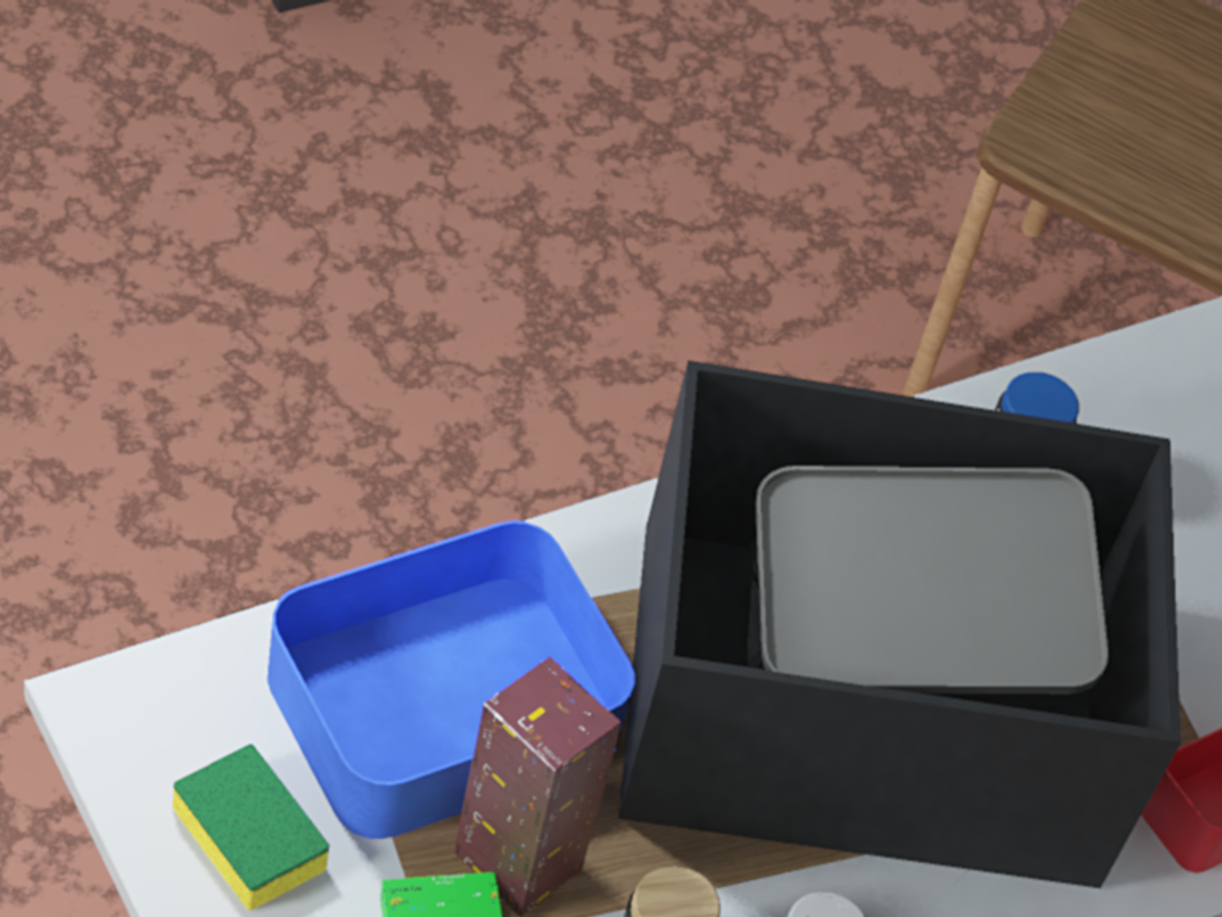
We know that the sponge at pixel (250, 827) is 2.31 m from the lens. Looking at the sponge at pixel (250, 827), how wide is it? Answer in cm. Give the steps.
Depth = 231.0 cm (as stated)
Edges: (209, 856), (292, 794)
Span in the image = √((292 − 209)² + (856 − 794)²) = 104 px
Focal length ≈ 3010 px
Actual span = depth × span in the image / focal length = 231.0 × 104 / 3010 = 8.0 cm
